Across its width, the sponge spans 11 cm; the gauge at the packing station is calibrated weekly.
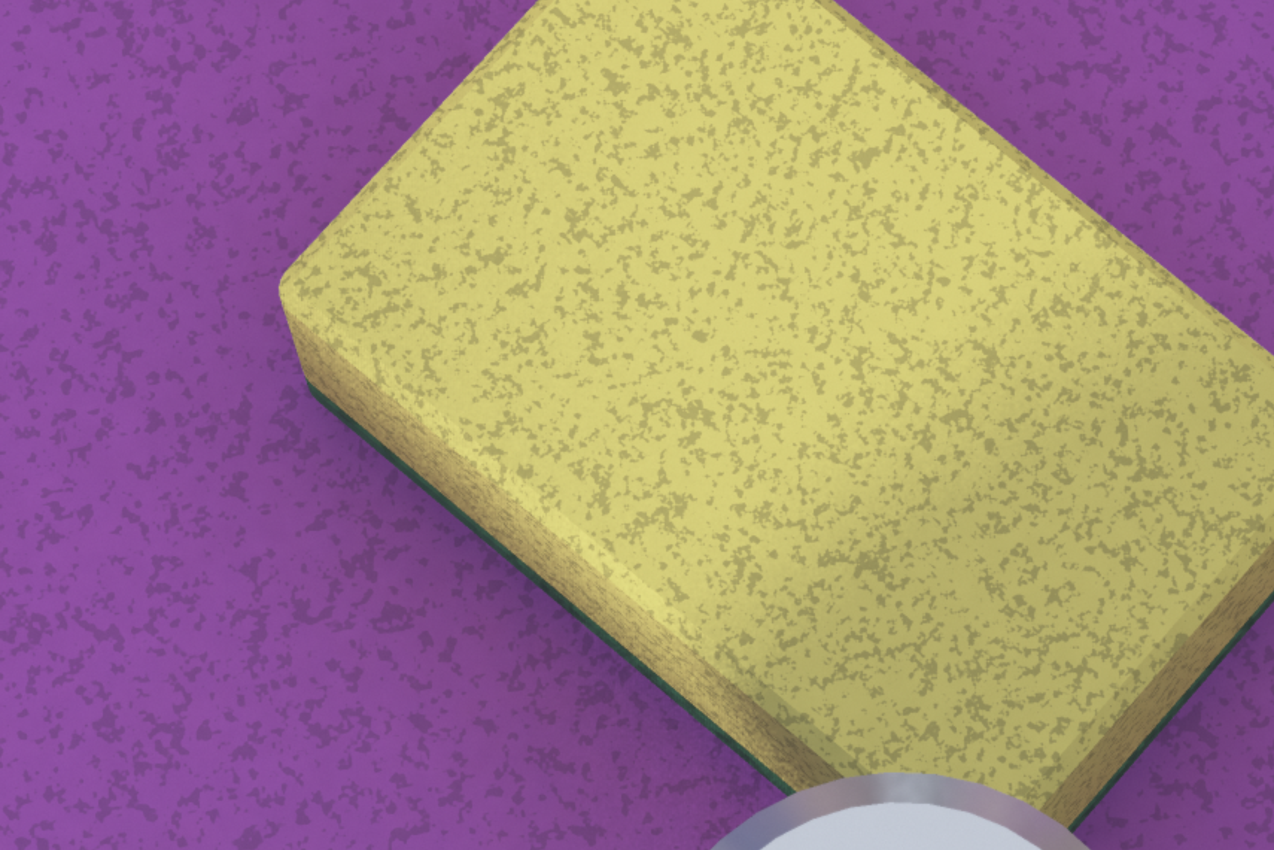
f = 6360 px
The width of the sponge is 11 cm.
